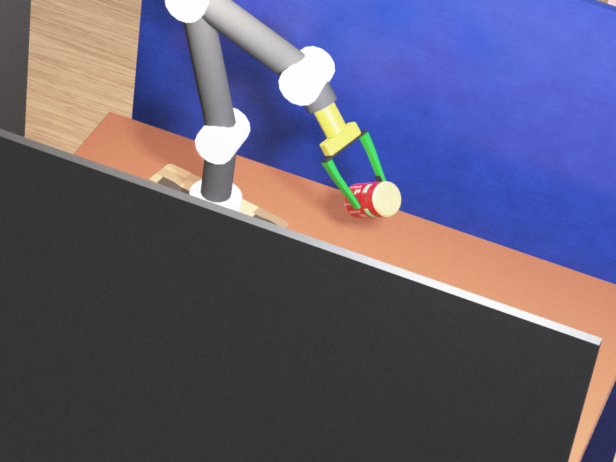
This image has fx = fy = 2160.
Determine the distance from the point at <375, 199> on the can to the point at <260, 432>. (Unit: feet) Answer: 2.1
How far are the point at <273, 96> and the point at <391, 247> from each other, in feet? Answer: 1.6
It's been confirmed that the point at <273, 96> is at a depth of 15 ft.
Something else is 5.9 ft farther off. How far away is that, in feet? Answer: 20.9
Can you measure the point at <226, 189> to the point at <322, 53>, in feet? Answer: 1.2
